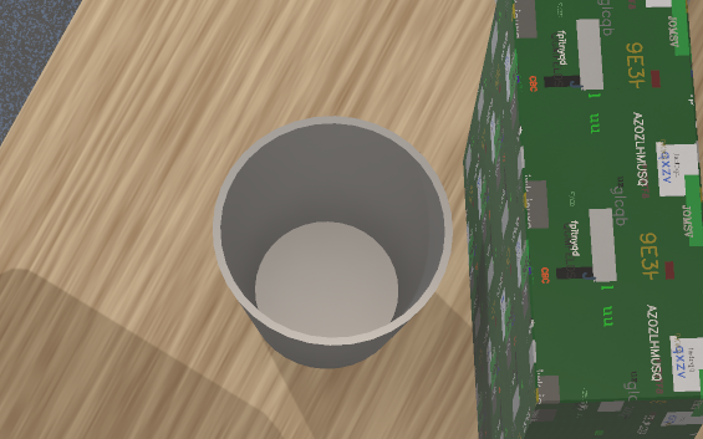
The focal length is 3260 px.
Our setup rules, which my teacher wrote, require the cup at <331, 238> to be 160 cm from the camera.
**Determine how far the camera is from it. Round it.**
132 cm

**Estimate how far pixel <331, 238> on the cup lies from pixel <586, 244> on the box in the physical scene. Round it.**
25 cm

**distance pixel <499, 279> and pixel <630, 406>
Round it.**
12 cm

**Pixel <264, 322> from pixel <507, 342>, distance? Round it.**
11 cm

